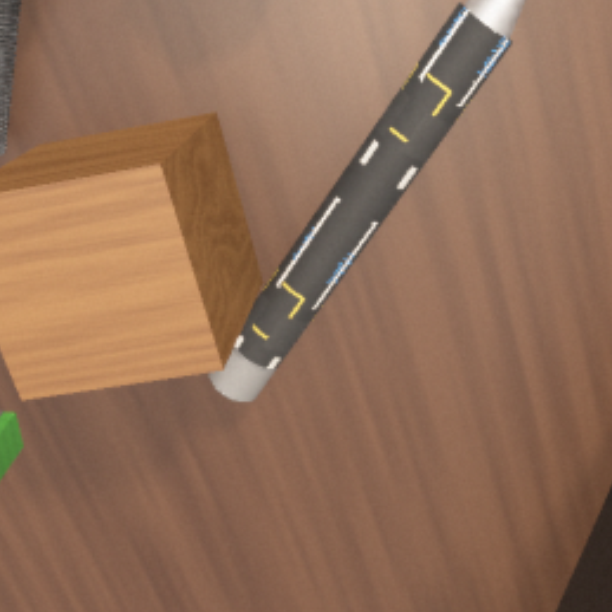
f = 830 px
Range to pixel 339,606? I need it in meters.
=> 0.217
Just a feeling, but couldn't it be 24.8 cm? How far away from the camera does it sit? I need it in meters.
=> 0.217
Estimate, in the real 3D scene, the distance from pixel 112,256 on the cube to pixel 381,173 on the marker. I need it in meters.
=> 0.05
